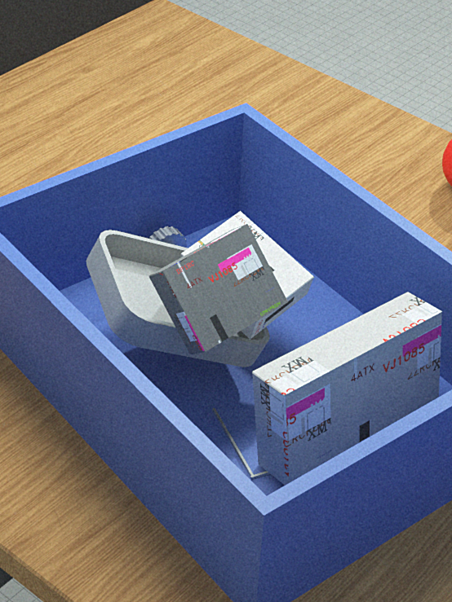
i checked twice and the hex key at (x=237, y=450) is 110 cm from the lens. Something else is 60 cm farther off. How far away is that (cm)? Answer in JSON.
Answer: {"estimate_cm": 170}
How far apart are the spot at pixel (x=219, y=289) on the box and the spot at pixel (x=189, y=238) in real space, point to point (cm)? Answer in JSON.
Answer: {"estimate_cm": 26.5}
